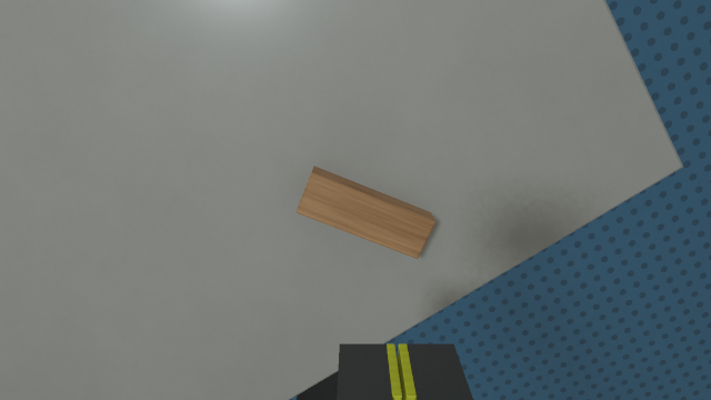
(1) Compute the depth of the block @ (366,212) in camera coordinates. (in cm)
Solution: 22.3 cm
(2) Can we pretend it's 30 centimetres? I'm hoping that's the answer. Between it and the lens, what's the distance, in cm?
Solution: 22.3 cm
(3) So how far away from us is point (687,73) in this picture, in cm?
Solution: 110.7 cm
